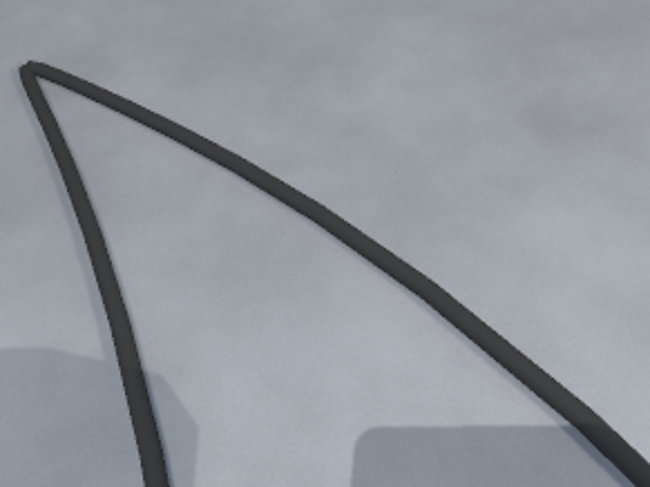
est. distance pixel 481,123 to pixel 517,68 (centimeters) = 3.5
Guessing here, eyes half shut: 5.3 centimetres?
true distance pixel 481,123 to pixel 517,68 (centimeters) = 3.5
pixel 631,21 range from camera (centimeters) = 31.4
